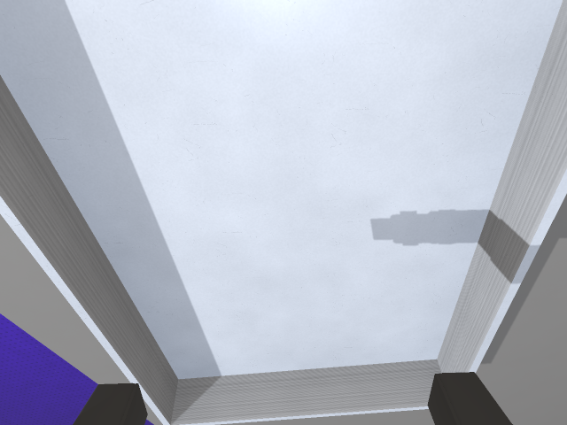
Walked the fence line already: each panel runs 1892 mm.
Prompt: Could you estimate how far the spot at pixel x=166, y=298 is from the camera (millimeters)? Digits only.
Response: 198

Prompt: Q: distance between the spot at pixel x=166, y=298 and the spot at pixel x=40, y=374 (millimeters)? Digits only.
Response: 1912

